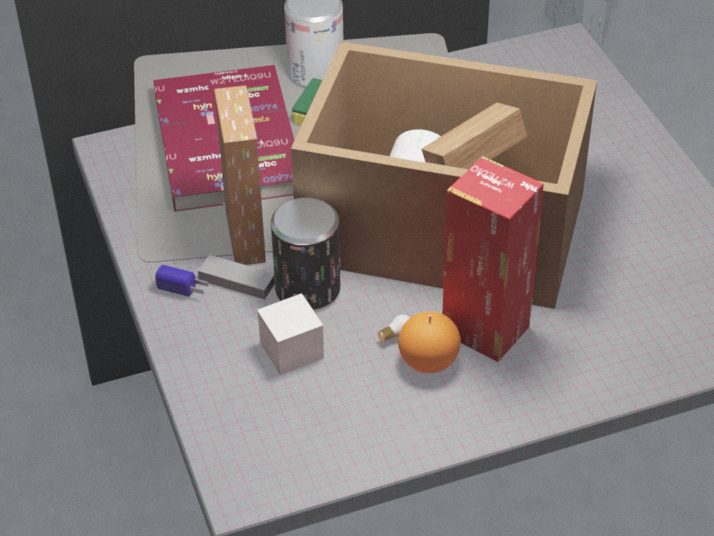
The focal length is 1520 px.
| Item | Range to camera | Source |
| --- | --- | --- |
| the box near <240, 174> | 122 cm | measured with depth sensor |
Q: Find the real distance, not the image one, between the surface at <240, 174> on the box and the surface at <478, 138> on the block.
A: about 20 cm
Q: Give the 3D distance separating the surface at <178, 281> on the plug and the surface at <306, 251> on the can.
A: about 12 cm
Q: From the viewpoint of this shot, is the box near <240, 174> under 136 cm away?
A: yes
